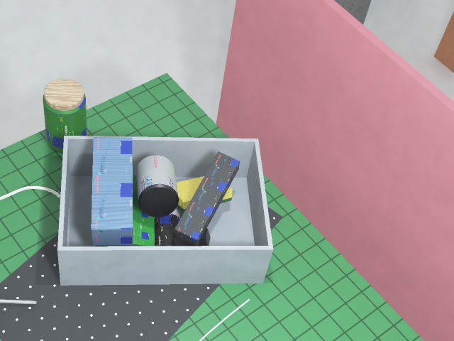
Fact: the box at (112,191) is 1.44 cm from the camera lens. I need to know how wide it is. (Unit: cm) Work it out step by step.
1.44 cm can't be right, so I'll go by the picture.
Depth ≈ 143.7 cm
Opposite edges: (92, 191), (132, 191)
Size in the image = 132 - 92 = 40 px
Focal length ≈ 800 px
Physical size = depth * size in the image / focal length = 143.7 * 40 / 800 = 7.2 cm
